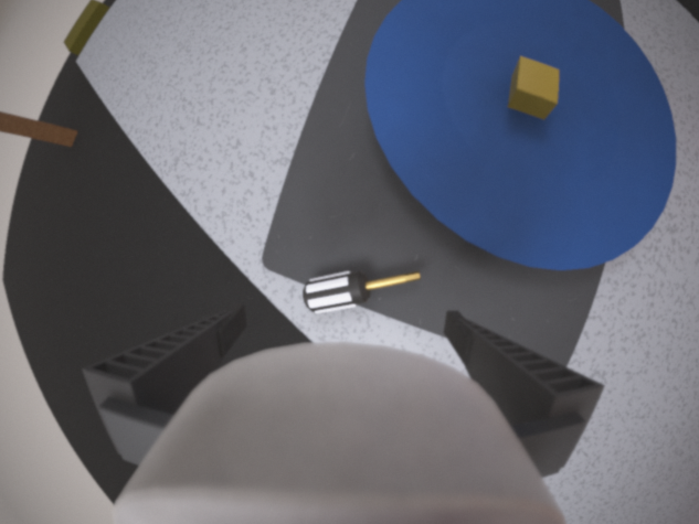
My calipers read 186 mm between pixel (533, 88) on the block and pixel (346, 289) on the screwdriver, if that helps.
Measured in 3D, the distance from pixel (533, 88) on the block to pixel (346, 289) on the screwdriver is 186 mm.
